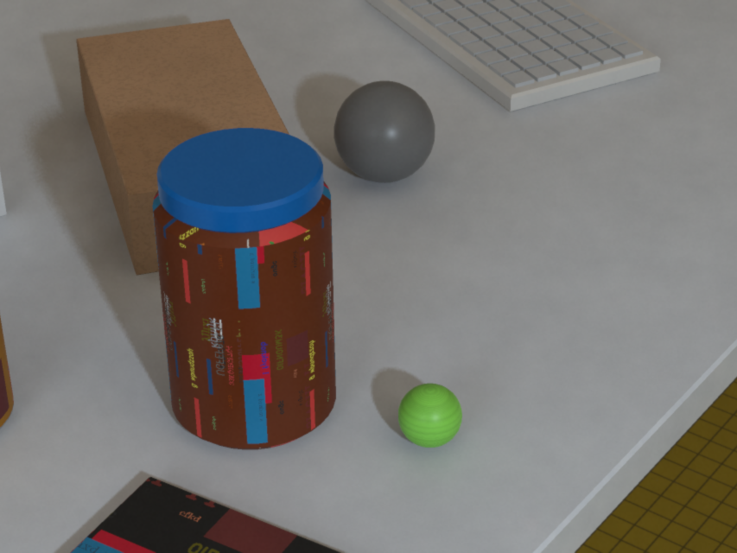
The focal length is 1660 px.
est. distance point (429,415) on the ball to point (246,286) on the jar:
12.1 cm.
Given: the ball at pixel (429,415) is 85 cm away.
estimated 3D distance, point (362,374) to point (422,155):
20.3 cm.
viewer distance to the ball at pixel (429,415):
85 cm.
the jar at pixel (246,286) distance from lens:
80.7 cm.
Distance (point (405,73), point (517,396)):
39.6 cm.
